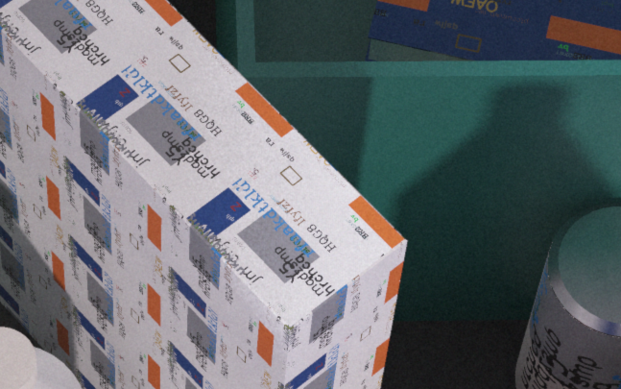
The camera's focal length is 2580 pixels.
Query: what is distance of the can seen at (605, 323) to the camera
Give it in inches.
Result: ~43.5 inches
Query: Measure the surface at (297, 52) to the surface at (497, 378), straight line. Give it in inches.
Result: ~8 inches
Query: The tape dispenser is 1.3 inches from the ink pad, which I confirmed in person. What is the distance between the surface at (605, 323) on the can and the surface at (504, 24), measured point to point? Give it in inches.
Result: ~9.3 inches
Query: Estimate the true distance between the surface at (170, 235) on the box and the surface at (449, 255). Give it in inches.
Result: ~9.2 inches
